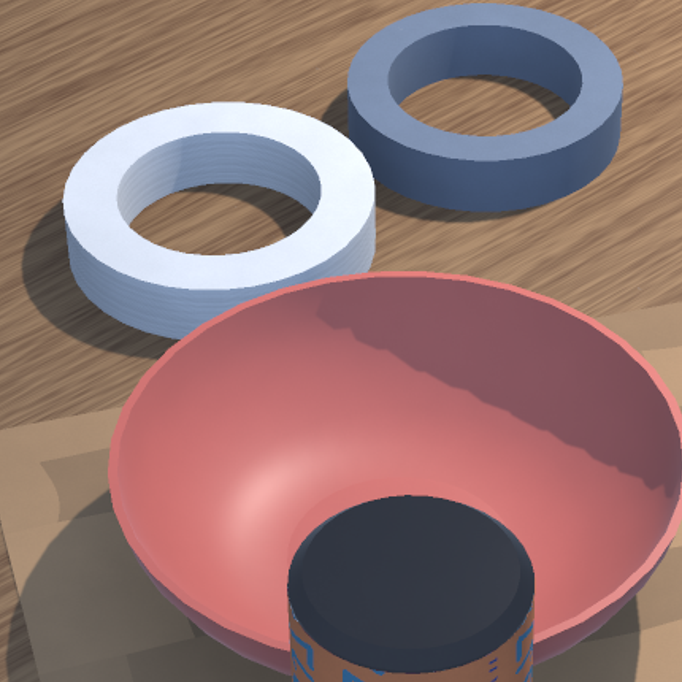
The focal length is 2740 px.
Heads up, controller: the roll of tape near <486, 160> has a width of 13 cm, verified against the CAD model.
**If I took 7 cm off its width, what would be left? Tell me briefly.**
Going by the figure you gave, it's 6 cm.

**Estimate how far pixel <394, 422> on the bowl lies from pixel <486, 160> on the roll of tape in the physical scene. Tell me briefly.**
17 cm

